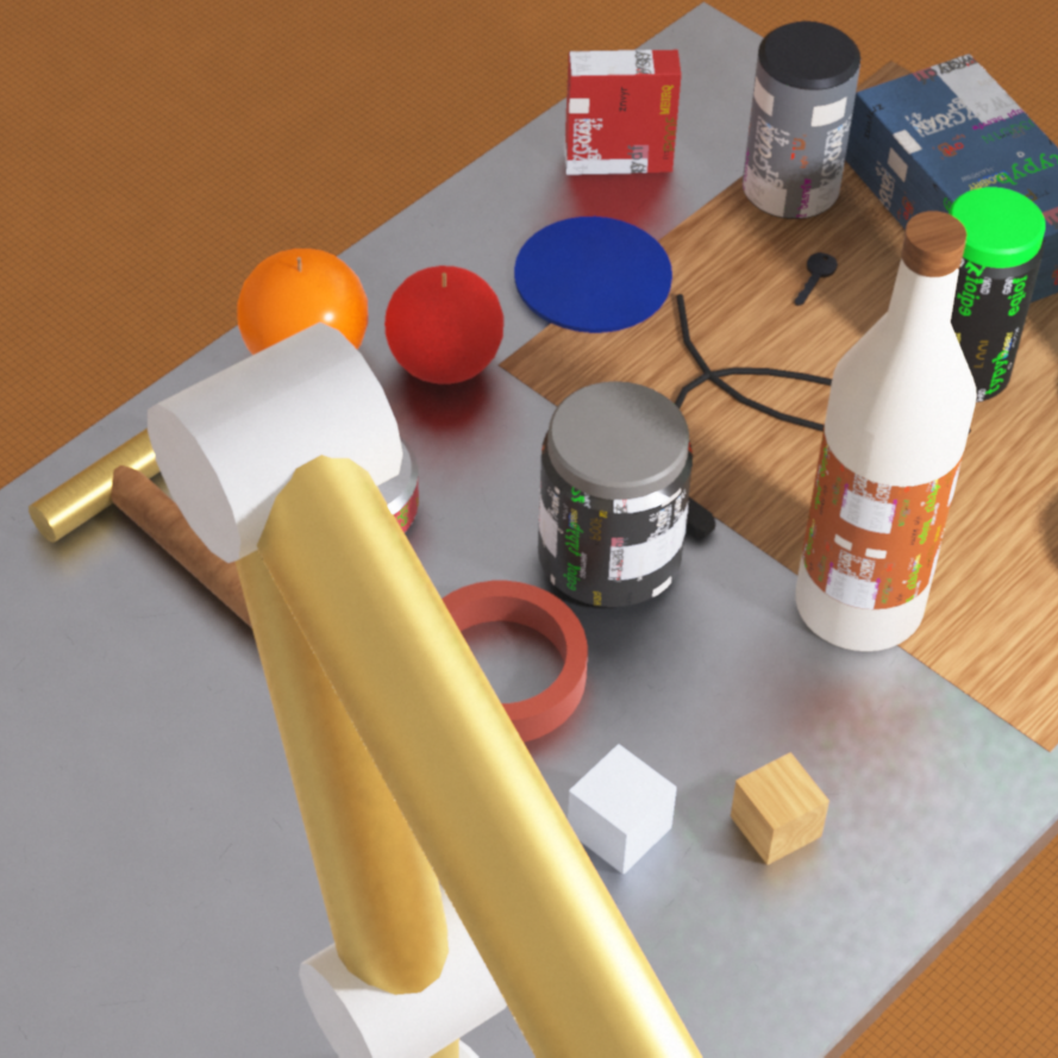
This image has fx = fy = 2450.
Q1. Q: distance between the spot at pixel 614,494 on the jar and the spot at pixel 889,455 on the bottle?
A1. roughly 0.16 m

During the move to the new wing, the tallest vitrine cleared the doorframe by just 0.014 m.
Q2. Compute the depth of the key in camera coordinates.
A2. roughly 1.62 m

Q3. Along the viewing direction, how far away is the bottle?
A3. roughly 1.29 m

